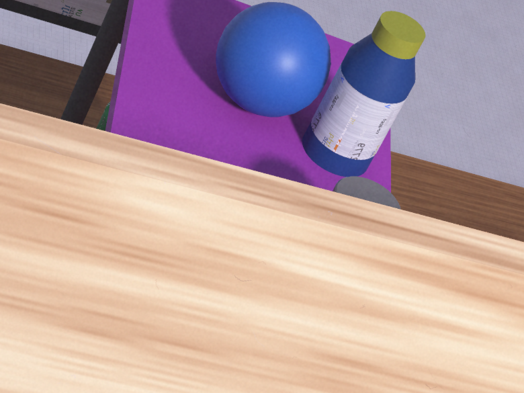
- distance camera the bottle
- 126 cm
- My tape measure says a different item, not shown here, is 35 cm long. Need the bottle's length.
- 11 cm
